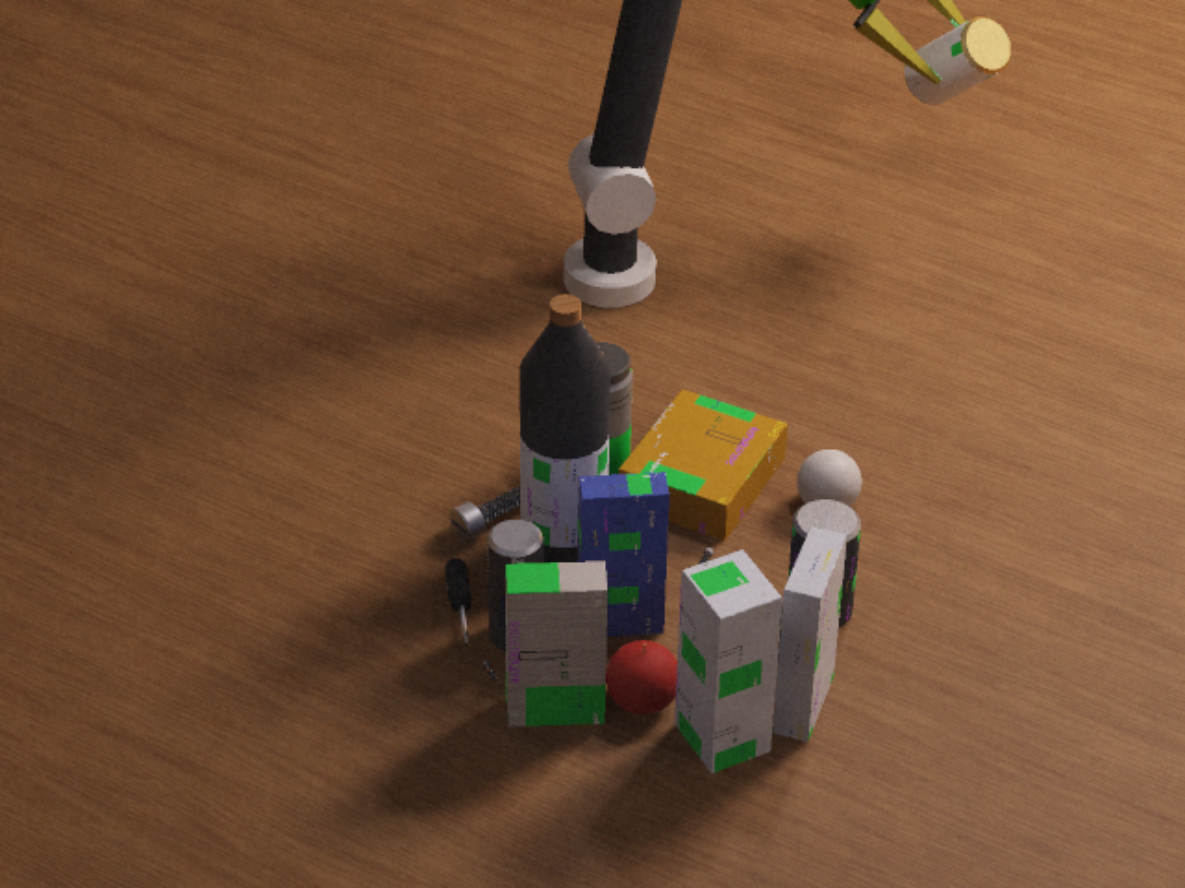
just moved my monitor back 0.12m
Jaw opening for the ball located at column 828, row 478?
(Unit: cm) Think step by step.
Distance from the camera ≈ 287.4 cm
Edge pixels: (799, 474), (860, 479)
Apparent size = √((860 − 799)² + (479 − 474)²) = 61 px
Focal length ≈ 2810 px
Physical size = distance from the camera × apparent size / focal length = 287.4 × 61 / 2810 = 6.2 cm
